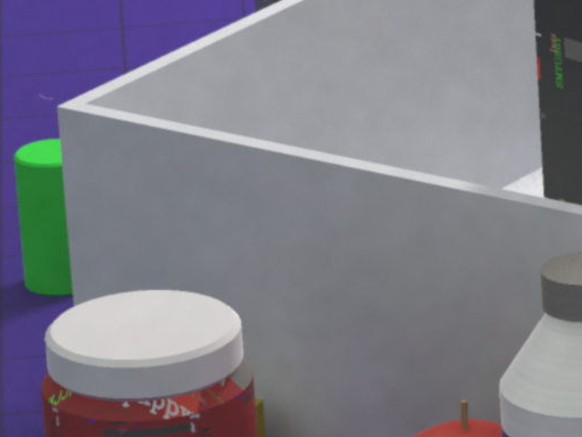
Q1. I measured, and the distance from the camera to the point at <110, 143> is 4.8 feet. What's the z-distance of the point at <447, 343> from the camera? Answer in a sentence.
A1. The camera is 4.6 feet from the point at <447, 343>.

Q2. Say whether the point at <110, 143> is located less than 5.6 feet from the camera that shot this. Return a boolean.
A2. true

